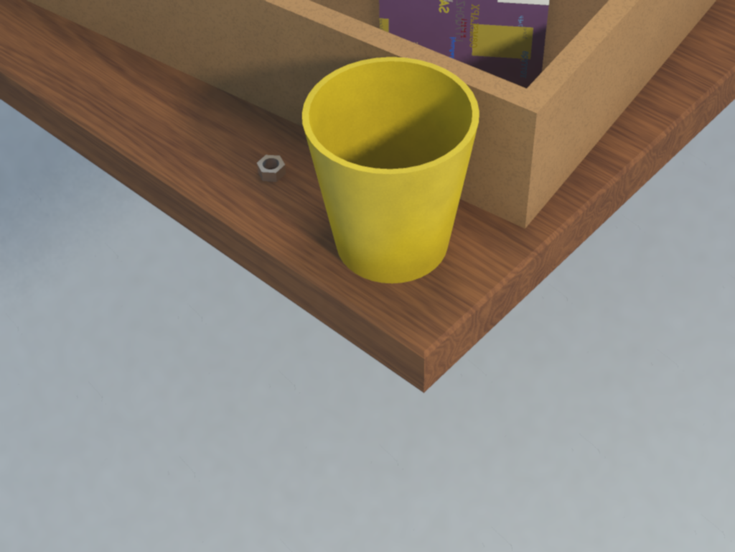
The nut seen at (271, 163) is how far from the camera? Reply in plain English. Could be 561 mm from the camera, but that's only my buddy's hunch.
The camera sees the nut seen at (271, 163) at a depth of 650 mm.
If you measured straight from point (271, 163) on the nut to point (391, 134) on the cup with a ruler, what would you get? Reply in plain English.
Point (271, 163) on the nut and point (391, 134) on the cup are 78 mm apart.
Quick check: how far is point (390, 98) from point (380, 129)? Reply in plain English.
The distance from point (390, 98) to point (380, 129) is 17 mm.
